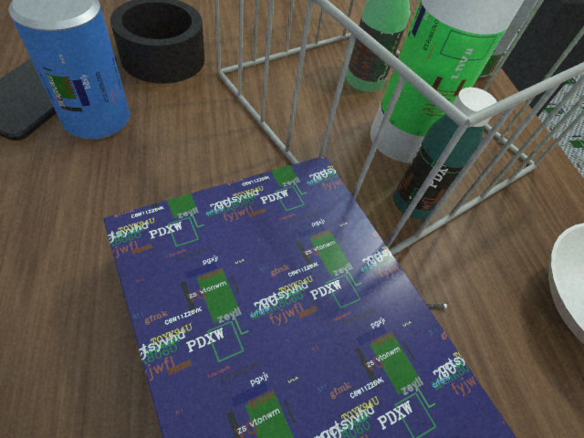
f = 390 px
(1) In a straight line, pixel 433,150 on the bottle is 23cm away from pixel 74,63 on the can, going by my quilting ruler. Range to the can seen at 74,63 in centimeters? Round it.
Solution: 24cm
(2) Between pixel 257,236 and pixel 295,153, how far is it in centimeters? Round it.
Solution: 12cm
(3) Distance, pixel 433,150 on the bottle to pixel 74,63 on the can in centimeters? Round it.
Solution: 23cm
